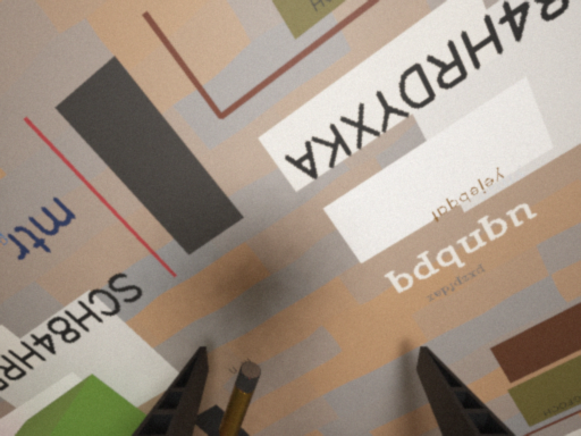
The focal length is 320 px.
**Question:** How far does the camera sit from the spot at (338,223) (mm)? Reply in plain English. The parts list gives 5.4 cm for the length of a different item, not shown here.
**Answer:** The spot at (338,223) is at a depth of 137 millimetres.

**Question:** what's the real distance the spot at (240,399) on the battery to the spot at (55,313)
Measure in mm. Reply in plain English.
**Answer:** A straight line from the spot at (240,399) on the battery to the spot at (55,313) would be 94 millimetres long.

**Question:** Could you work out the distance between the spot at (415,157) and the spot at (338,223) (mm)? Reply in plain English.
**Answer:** A string stretched from the spot at (415,157) to the spot at (338,223) would measure 40 millimetres.

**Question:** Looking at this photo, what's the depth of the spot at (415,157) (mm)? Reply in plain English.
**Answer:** Seen from the camera, the spot at (415,157) lies at a depth of 128 millimetres.

